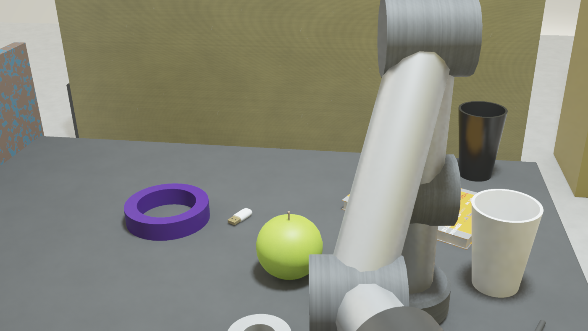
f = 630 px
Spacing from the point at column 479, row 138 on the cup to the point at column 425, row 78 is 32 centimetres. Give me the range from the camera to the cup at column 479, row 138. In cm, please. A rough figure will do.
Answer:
68 centimetres
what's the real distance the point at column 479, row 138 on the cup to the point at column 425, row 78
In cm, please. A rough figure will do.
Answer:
32 centimetres
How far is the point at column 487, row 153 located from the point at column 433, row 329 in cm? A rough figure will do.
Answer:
41 centimetres
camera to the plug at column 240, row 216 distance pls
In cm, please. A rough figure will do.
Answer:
64 centimetres
